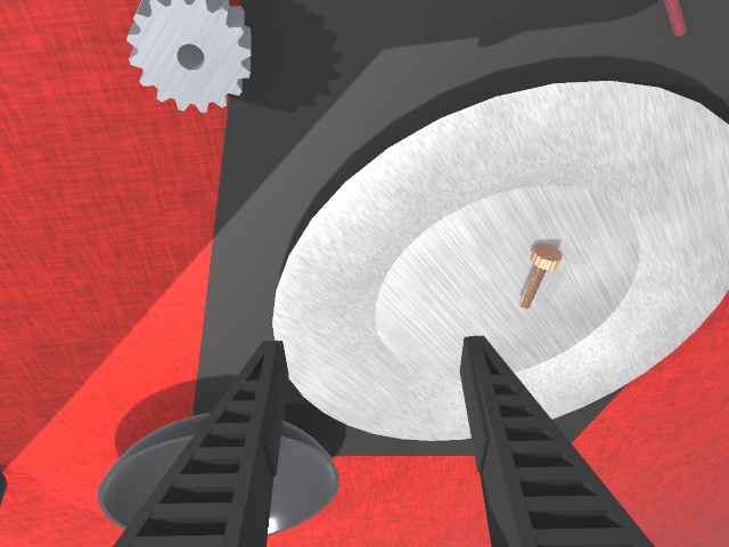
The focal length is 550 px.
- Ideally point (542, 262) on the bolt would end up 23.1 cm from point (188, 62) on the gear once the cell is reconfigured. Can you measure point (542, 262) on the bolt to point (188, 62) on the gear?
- 18.2 cm
